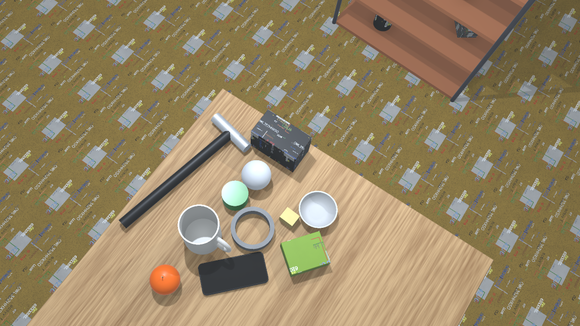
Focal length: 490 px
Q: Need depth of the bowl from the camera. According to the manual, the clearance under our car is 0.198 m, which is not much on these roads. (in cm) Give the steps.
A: Actual size ≈ 8.5 cm
Edges: (304, 195), (331, 222)
Apparent size = sqrt((331 - 304)^2 + (222 - 195)^2) = 38 px
Depth = focal length * actual size / apparent size = 490 * 8.5 / 38 = 109.6 cm
